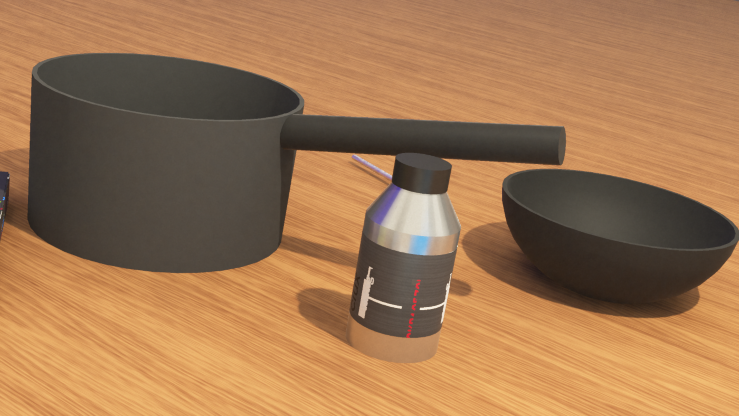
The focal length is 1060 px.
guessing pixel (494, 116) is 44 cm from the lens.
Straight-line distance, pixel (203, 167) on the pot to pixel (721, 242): 35.3 cm.
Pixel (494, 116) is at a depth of 118.5 cm.
